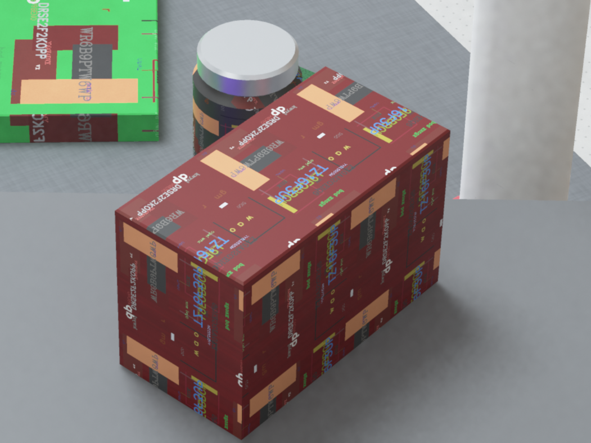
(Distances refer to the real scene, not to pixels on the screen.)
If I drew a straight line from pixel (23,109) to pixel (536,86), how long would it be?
0.488 metres.

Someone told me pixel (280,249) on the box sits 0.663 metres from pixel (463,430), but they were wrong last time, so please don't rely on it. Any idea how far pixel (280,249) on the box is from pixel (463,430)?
0.106 metres.

